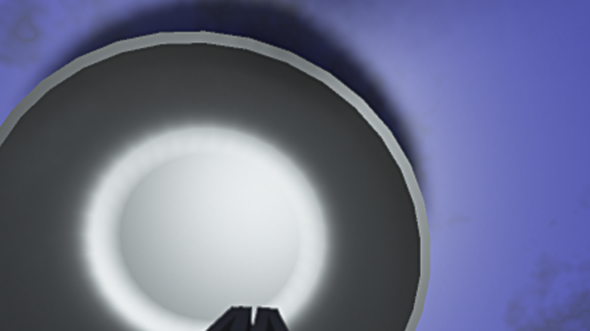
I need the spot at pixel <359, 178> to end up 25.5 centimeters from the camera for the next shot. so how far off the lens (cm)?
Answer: 20.8
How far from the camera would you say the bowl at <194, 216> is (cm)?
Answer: 22
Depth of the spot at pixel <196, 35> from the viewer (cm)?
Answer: 18.4
